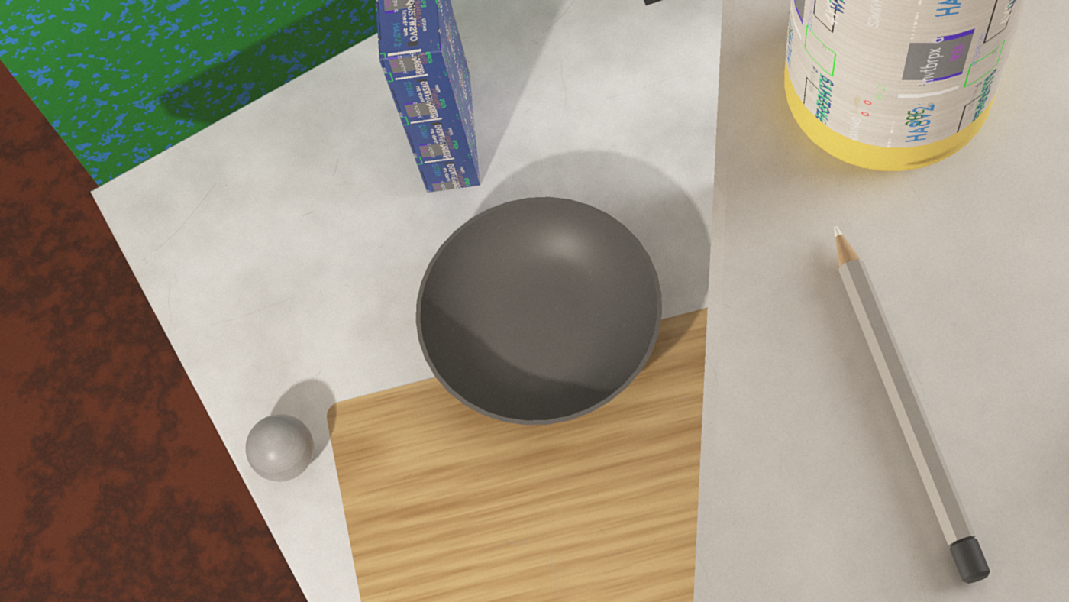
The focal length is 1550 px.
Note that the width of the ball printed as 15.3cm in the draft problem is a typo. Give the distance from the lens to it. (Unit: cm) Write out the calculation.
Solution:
Actual span ~ 4.2 cm
Endpoints: (246, 447), (313, 447)
Span in the image = 313 - 246 = 67 px
Distance from the camera = focal length * actual span / span in the image = 1550 * 4.2 / 67 = 97.2 cm
